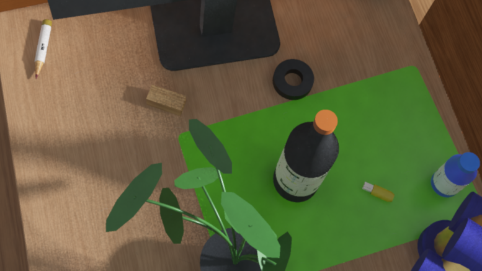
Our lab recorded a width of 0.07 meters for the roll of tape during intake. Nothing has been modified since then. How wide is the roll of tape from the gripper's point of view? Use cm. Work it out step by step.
Physical span = 7.0 cm (given)
No estimate is needed, so the answer is 7.0 cm.
